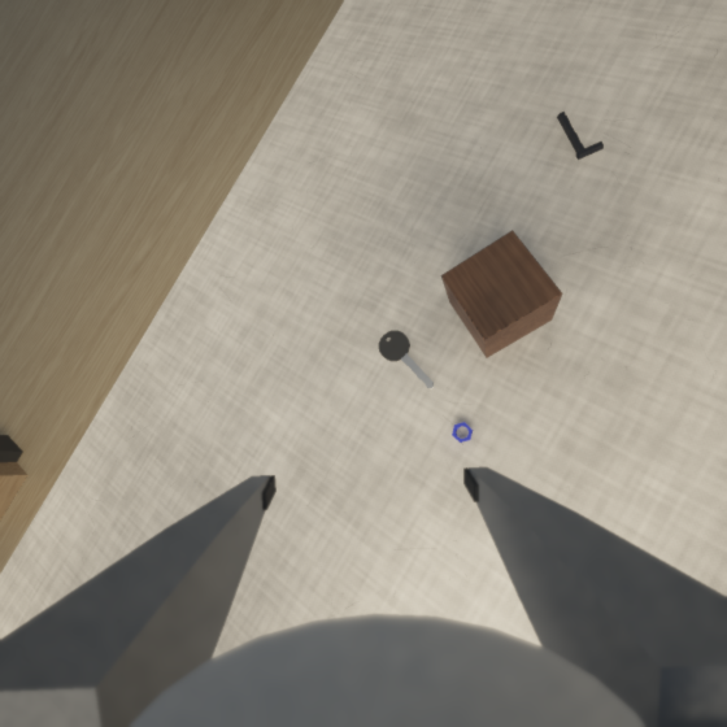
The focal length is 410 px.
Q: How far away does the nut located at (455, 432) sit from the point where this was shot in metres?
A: Around 0.287 metres.
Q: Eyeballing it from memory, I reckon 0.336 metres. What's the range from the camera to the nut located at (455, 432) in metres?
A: Around 0.287 metres.
